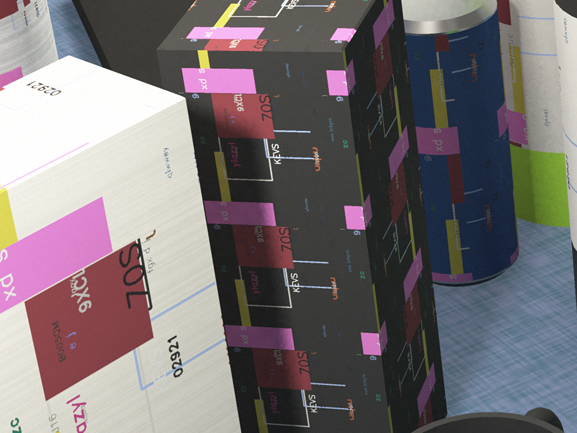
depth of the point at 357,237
The range from the camera to the point at 357,237 is 79.2 cm.
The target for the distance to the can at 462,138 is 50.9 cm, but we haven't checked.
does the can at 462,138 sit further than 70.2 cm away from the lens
Yep.
